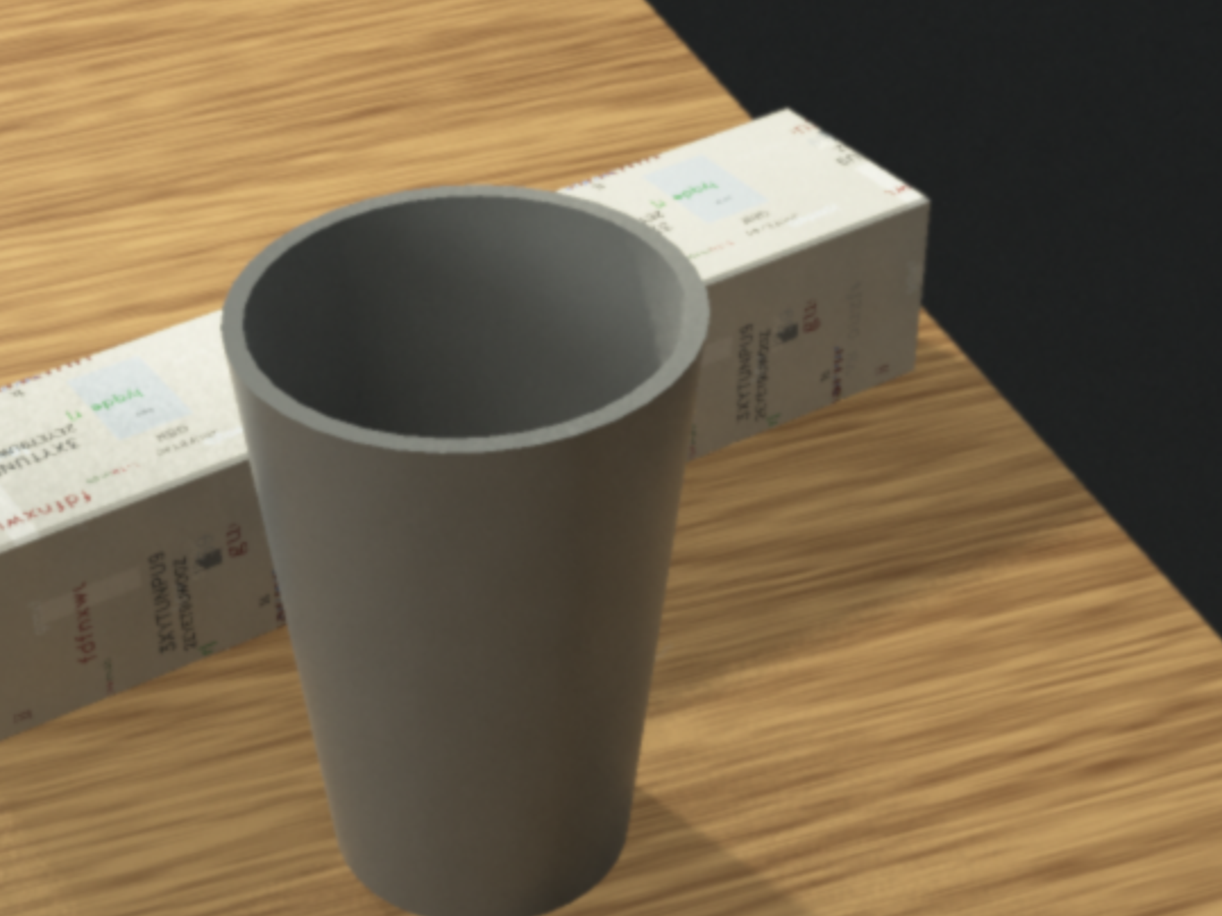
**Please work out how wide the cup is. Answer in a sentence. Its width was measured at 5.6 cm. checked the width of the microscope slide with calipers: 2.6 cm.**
In reality, the cup is 5.6 cm wide.

